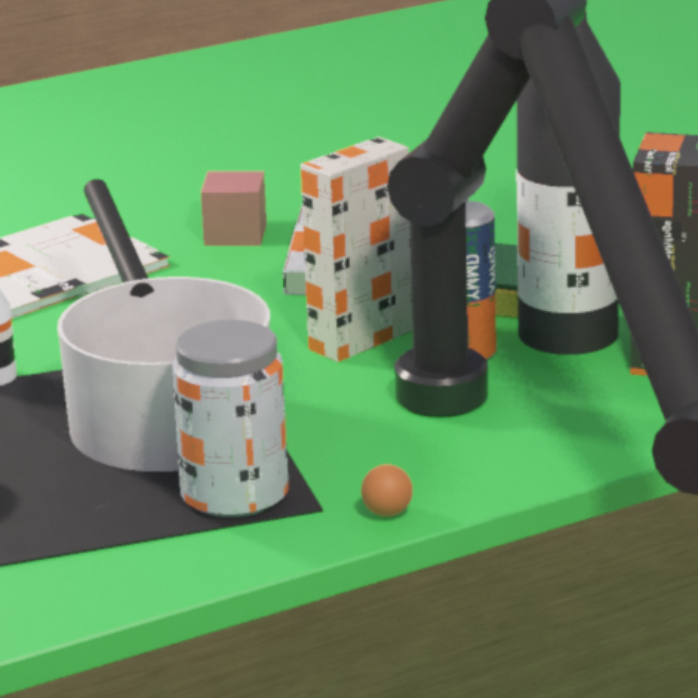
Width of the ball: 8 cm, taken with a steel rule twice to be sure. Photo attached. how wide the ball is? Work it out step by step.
True span = 8.0 cm, as given
So the width is 8.0 cm.
